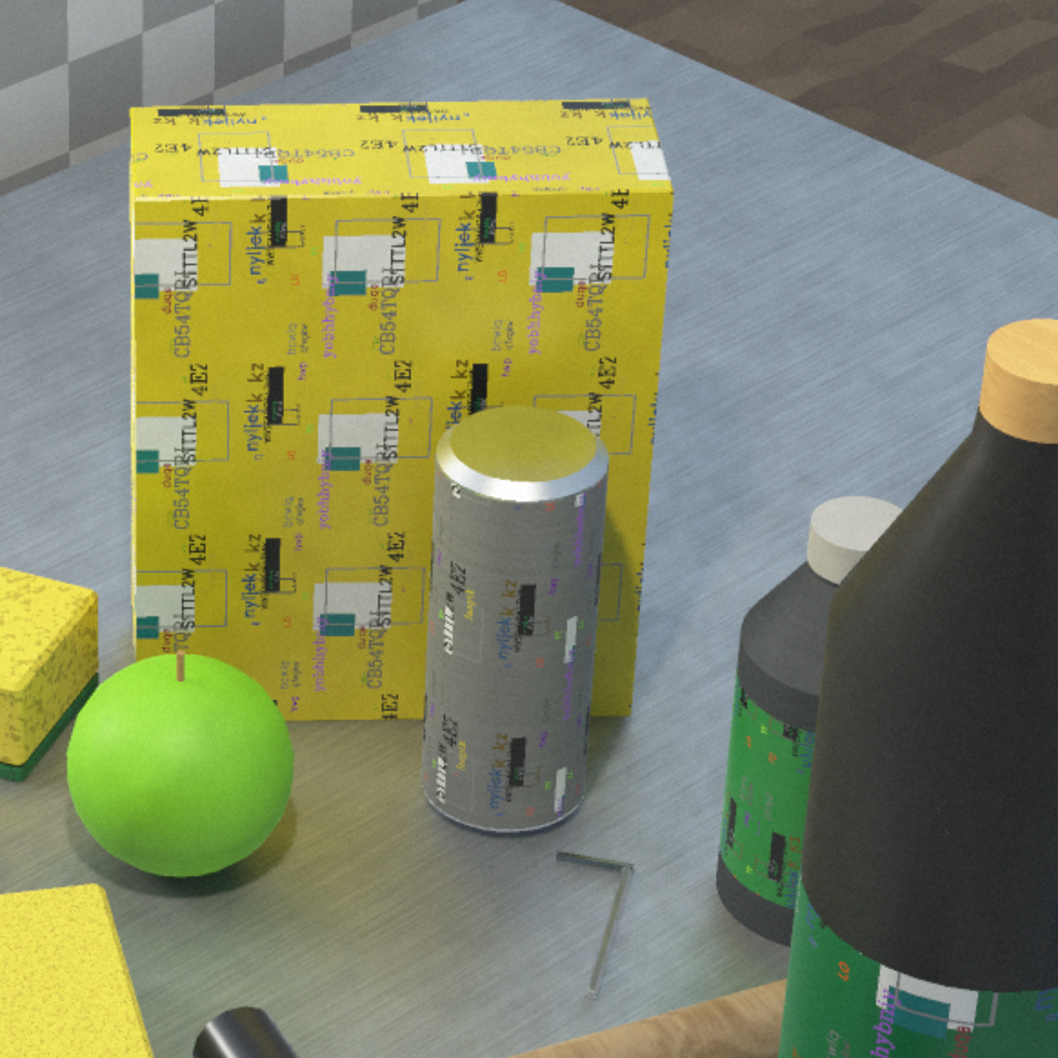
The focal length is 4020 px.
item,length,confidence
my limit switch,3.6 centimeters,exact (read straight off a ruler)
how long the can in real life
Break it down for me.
Distance ≈ 126.7 cm
Edges: (504, 833), (524, 407)
Size in pixels = √((524 - 504)² + (833 - 407)²) = 426 px
True size = distance × size in pixels / focal length = 126.7 × 426 / 4020 = 13.4 cm
